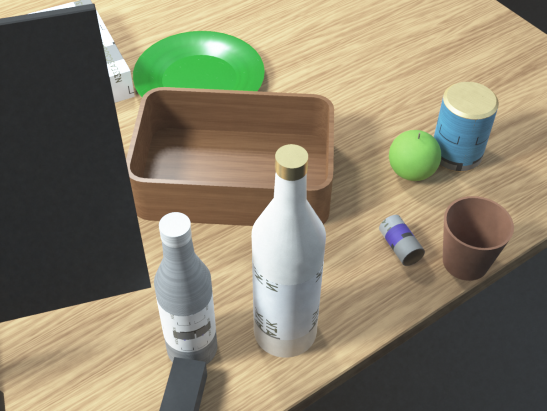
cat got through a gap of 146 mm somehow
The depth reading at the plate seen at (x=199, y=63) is 1244 mm.
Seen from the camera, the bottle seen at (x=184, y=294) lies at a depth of 786 mm.
